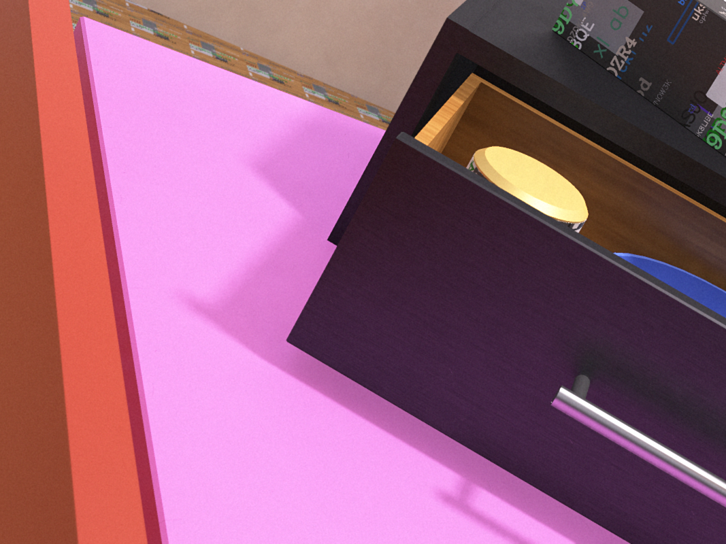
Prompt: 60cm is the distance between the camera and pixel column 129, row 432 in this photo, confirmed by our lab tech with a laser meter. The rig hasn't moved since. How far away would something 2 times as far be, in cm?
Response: 120

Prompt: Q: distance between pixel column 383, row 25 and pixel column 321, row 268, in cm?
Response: 402

